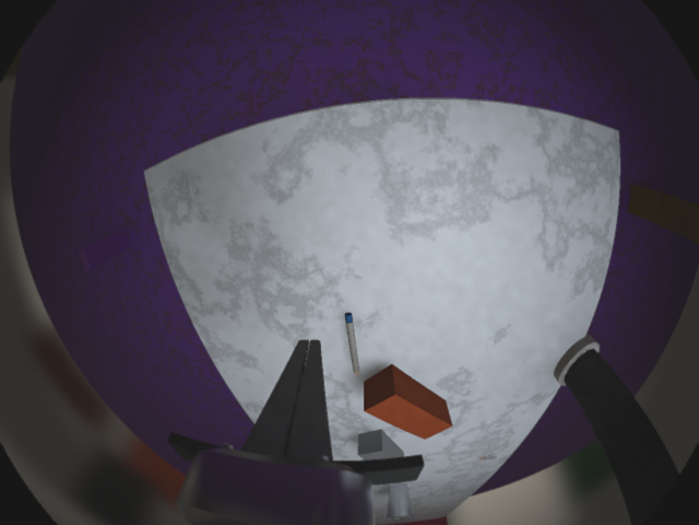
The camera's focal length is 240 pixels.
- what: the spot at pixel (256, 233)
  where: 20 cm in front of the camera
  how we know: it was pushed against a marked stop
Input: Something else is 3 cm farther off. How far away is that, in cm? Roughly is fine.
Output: It works out to 23 cm.
